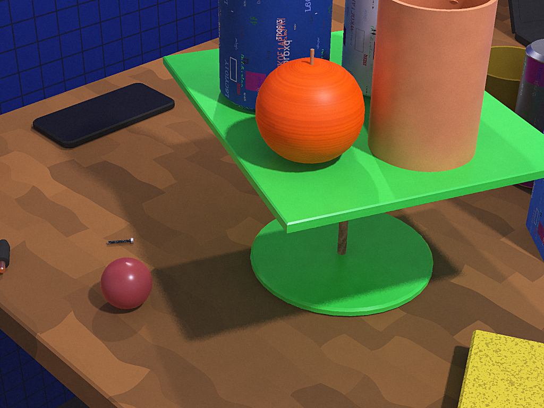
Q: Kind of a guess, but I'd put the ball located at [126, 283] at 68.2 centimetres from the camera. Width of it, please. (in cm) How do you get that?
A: Distance from the camera ≈ 71.4 cm
Opposite edges: (100, 283), (152, 283)
Size in the image = 152 - 100 = 52 px
Focal length ≈ 940 px
True size = distance from the camera * size in the image / focal length = 71.4 * 52 / 940 = 3.9 cm
